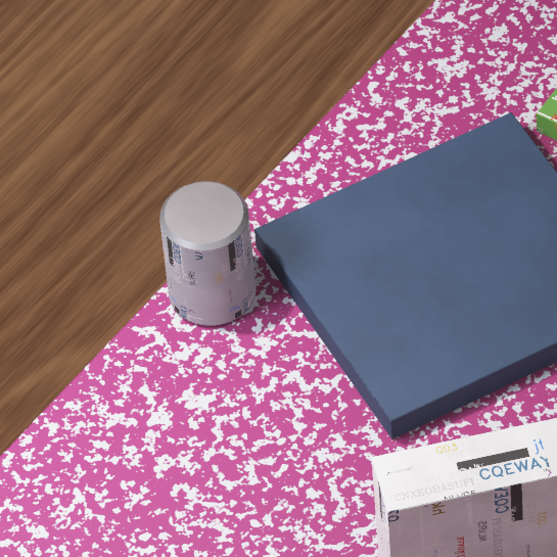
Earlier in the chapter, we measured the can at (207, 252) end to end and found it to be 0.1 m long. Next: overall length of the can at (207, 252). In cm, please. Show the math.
Physical size ≈ 10.0 cm (from the question)
So the length is 10.0 cm.
